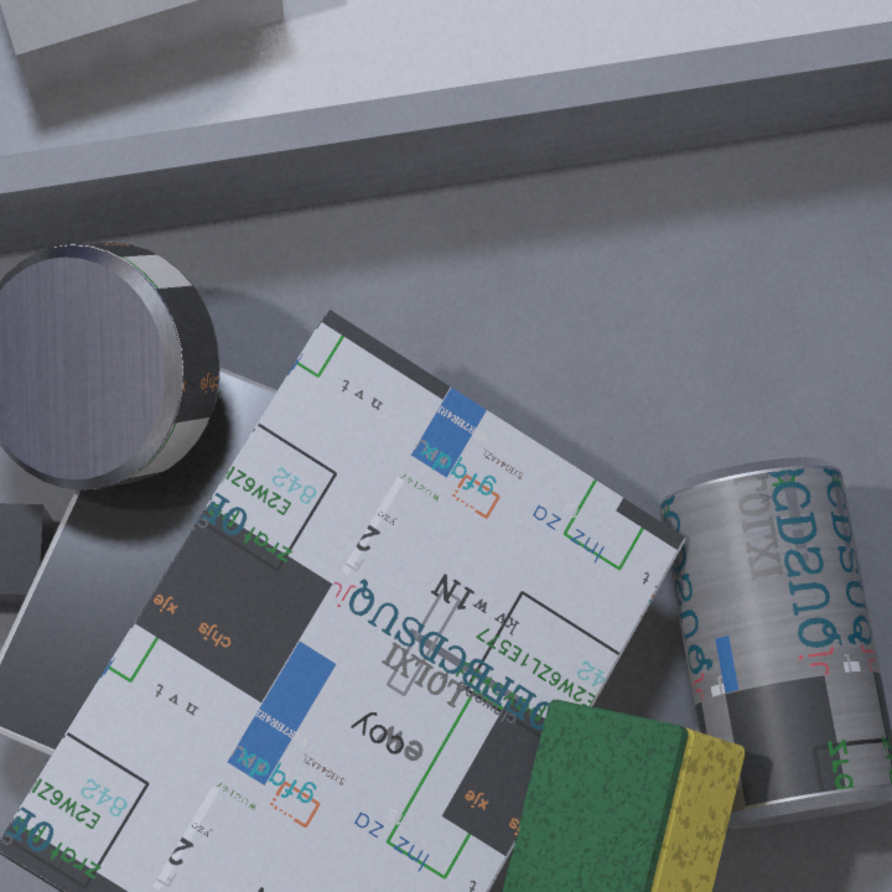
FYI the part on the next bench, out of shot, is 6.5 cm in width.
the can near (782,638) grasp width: 6.5 cm.
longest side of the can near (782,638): 12.4 cm.
